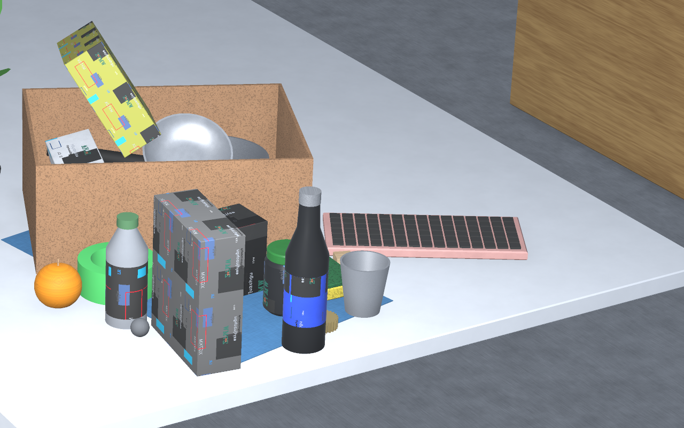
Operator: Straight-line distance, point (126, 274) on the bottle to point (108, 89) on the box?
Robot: approx. 32 cm
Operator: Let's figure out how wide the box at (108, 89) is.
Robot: approx. 7 cm
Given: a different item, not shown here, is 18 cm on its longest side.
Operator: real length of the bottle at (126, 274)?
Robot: approx. 17 cm
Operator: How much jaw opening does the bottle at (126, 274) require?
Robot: approx. 6 cm
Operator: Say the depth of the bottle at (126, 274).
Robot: approx. 351 cm
